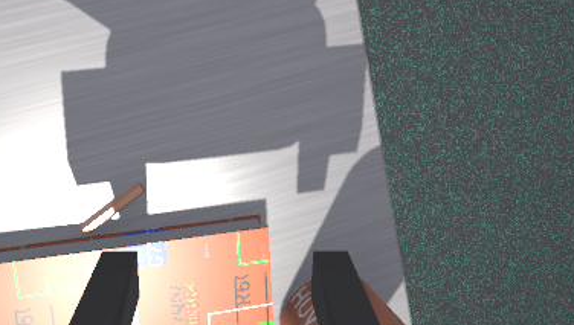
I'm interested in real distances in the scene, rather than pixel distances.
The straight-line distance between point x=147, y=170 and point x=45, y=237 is 2.1 inches.
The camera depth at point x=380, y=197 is 9.9 inches.
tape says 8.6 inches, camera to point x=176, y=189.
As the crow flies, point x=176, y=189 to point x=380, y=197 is 4.1 inches.
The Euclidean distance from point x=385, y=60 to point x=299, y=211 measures 36.2 inches.
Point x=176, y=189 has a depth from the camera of 8.6 inches.
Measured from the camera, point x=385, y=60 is 43.2 inches away.
